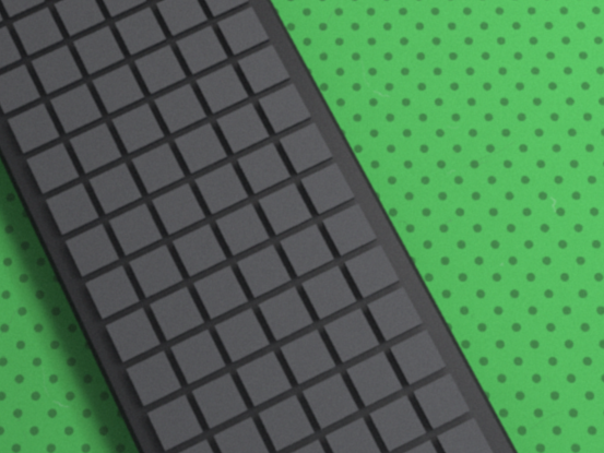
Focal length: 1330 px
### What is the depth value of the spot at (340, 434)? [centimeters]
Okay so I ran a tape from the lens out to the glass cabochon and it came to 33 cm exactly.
51

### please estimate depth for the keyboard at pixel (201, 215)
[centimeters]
53

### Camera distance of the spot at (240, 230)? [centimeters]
53

